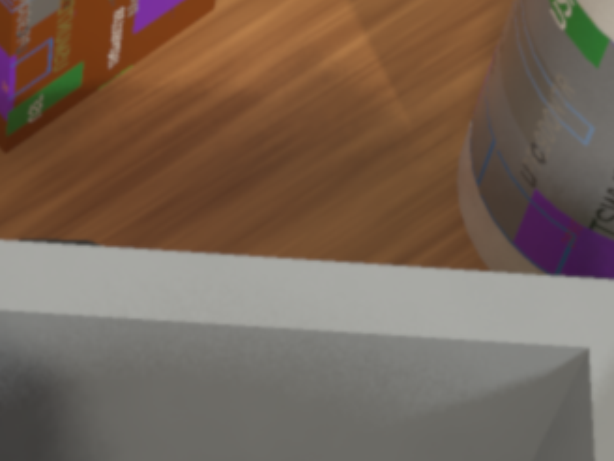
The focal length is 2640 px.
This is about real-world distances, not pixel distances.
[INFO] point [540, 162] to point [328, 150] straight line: 6.3 cm.
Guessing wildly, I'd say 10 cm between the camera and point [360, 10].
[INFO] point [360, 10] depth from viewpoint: 56.5 cm.
